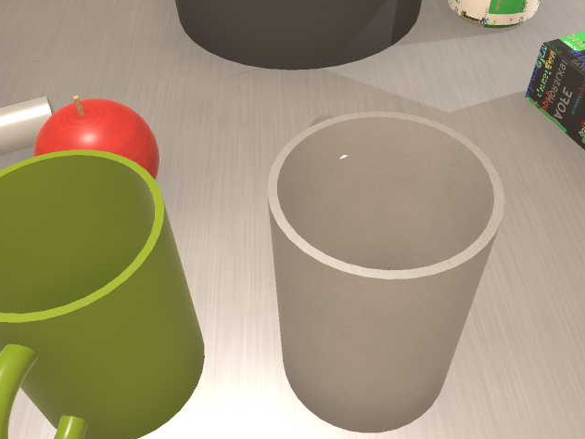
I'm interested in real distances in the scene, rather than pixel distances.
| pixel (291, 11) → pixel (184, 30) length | 11.1 cm |
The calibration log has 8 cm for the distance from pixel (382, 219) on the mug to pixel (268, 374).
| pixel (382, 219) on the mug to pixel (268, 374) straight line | 8 cm |
